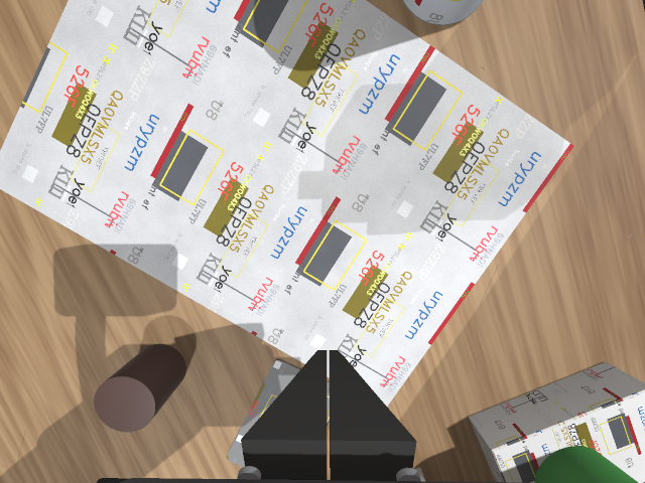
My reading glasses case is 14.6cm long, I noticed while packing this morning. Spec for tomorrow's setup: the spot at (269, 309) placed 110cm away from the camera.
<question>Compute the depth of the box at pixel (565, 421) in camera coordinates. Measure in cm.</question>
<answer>16.8cm.</answer>
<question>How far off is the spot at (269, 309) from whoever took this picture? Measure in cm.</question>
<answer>18.6cm.</answer>
